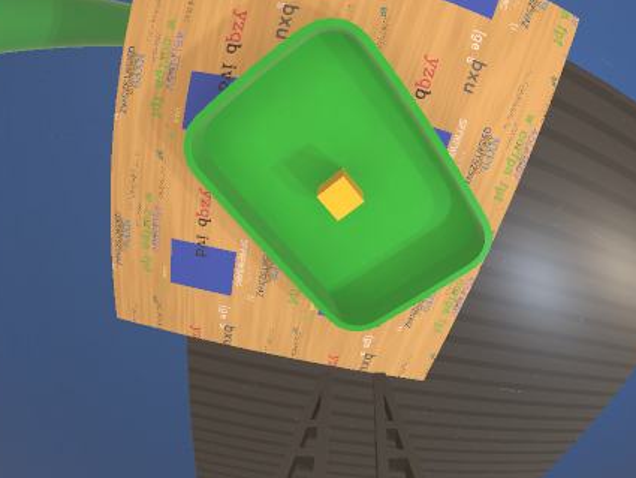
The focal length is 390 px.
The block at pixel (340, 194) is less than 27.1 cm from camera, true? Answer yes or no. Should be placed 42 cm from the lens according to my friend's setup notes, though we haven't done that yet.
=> no
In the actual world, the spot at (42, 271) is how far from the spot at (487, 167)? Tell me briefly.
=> Close to 171.1 cm.
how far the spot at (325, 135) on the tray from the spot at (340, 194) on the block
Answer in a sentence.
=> It comes to 5.8 cm.
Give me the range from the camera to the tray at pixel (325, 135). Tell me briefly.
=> Depth: 35.2 cm.
